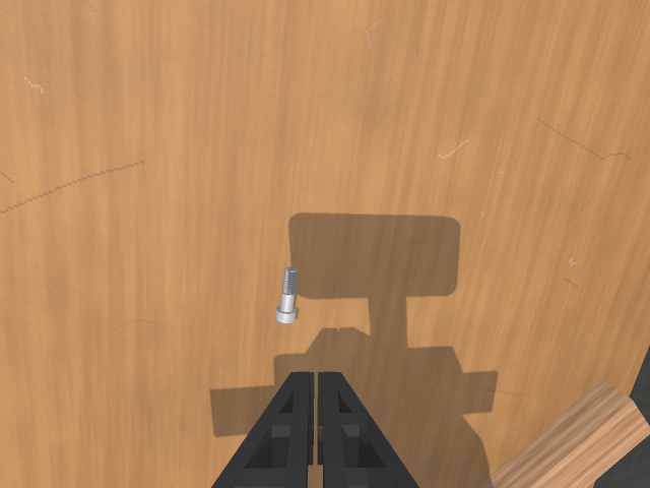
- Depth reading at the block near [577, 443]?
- Depth: 187 millimetres.
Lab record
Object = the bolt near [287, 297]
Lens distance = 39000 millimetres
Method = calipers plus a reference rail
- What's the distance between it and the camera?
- Roughly 140 millimetres. The 39000 millimetres figure must have the wrong number or unit.
